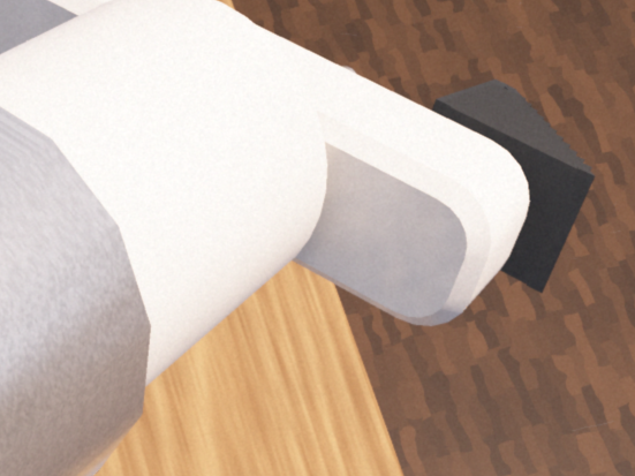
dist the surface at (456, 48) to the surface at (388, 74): 7 centimetres.
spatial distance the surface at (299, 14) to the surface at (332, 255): 110 centimetres.
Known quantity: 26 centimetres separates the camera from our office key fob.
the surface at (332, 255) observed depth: 30 centimetres.
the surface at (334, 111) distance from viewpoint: 29 centimetres.
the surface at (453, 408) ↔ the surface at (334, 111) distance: 95 centimetres.
